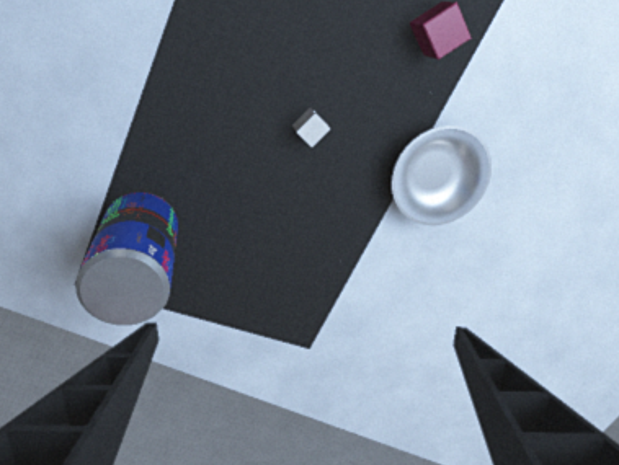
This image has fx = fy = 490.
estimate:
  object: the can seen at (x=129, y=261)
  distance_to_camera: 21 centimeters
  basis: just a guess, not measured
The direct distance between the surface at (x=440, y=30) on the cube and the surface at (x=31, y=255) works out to 42.1 centimeters.
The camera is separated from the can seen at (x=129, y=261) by 35 centimeters.
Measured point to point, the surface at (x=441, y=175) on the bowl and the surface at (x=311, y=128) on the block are 15.4 centimeters apart.
